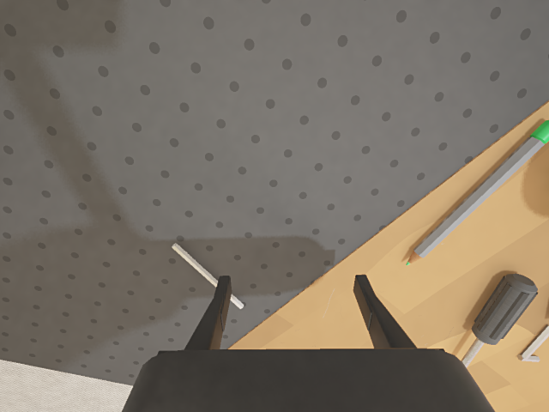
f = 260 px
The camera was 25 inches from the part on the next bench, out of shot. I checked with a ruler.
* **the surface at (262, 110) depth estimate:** 5.6 inches
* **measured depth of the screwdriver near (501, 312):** 7.9 inches
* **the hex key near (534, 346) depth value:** 9.4 inches
